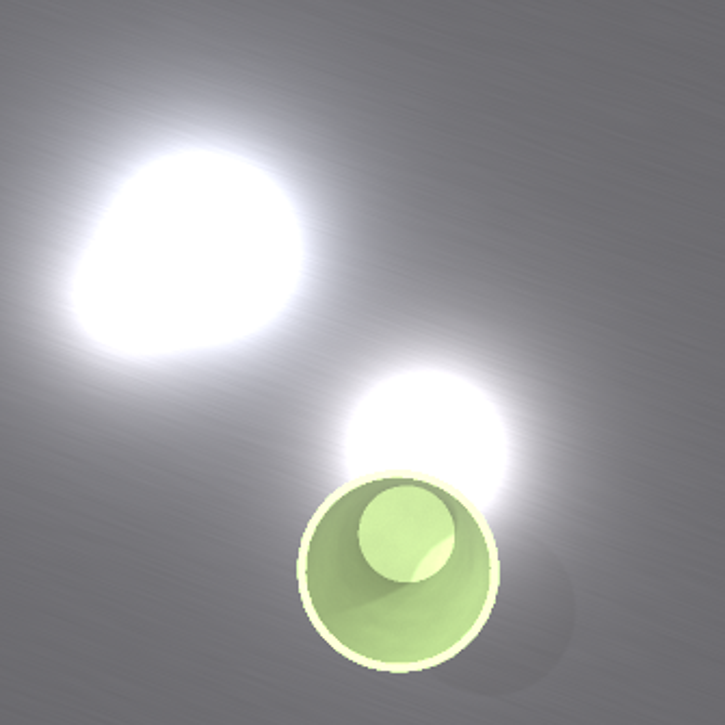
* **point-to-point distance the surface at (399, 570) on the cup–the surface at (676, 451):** 142 mm
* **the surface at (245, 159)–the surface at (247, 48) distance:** 54 mm
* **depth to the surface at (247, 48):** 470 mm
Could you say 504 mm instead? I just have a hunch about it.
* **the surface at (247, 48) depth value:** 470 mm
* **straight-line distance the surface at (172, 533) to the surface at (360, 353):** 125 mm
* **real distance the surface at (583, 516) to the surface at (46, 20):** 354 mm
